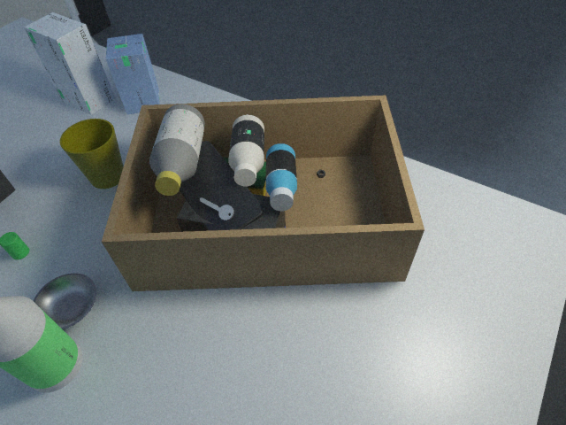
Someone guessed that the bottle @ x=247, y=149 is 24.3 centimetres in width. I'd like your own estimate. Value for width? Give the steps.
Depth ≈ 59.7 cm
Opposite edges: (230, 148), (264, 152)
Apparent span = √((264 − 230)² + (152 − 148)²) = 34 px
Focal length ≈ 430 px
Physical span = depth × apparent span ÷ focal length = 59.7 × 34 ÷ 430 = 4.7 cm
